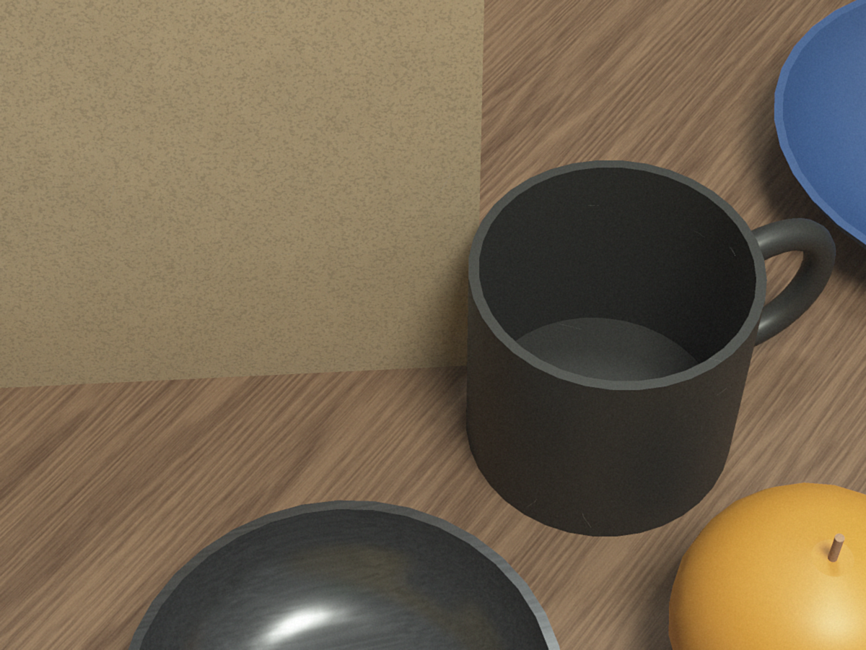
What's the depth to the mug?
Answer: About 0.57 meters from the camera.
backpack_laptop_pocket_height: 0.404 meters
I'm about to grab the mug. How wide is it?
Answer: It's about 0.087 meters across.
